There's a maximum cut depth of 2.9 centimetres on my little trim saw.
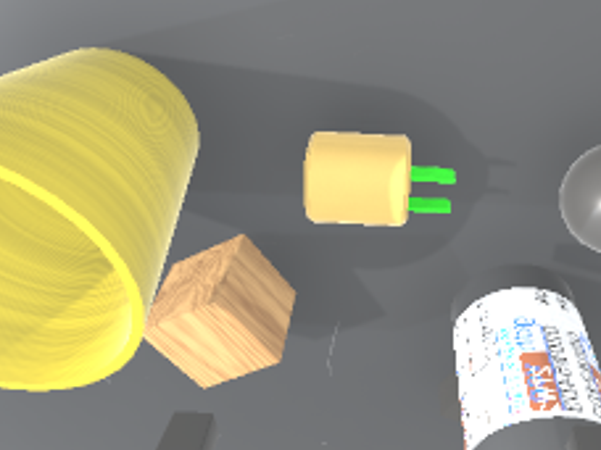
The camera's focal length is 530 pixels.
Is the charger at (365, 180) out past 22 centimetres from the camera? No.
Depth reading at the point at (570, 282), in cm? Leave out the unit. 22.2
